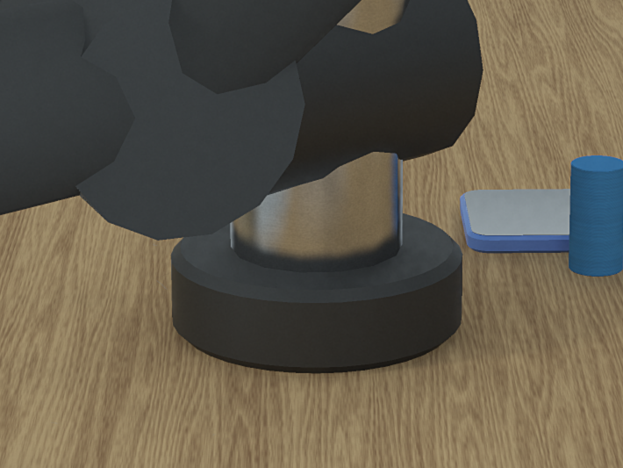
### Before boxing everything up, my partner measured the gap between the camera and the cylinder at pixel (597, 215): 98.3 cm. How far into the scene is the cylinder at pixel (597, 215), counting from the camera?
98.3 cm

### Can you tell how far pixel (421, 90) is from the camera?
approximately 90.3 cm

